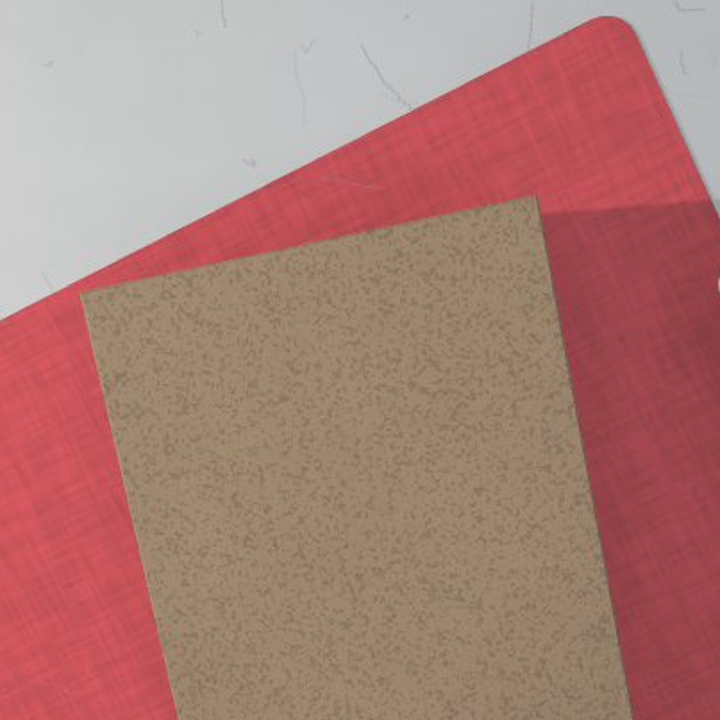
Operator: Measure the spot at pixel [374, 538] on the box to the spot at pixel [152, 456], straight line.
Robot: Roughly 66 millimeters.
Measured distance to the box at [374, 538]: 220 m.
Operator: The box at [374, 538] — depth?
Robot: That 220 m doesn't fit this picture. I'd estimate 215 millimeters.
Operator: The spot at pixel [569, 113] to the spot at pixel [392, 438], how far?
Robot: I get 129 millimeters.
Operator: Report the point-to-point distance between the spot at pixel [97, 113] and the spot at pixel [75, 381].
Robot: About 91 millimeters.
